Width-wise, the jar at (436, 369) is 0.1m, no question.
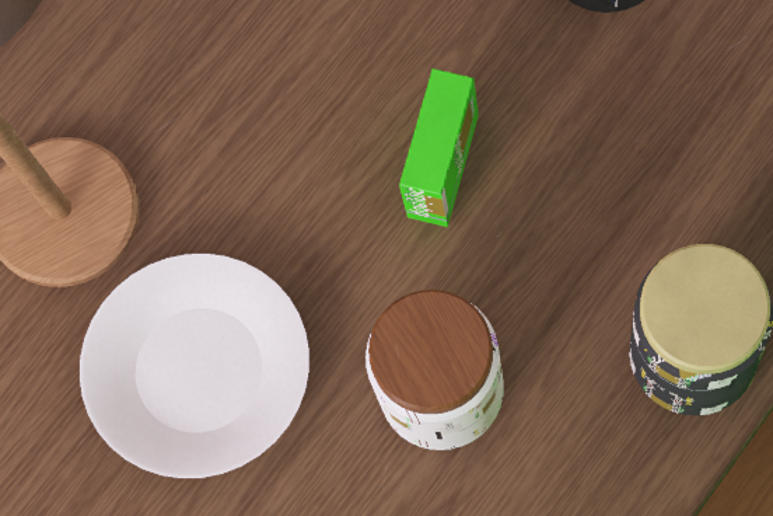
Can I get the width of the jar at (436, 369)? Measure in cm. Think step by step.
True size = 10.0 cm (your figure)
Answer: 10.0 cm
